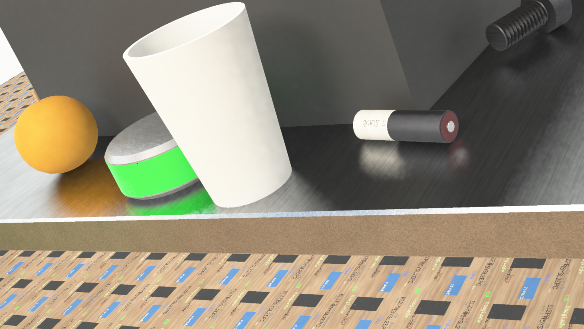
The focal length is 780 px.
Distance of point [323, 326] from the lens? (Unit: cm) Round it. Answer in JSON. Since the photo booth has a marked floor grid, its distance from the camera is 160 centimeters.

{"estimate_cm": 160}

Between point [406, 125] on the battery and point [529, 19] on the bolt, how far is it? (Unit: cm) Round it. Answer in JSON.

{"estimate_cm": 13}

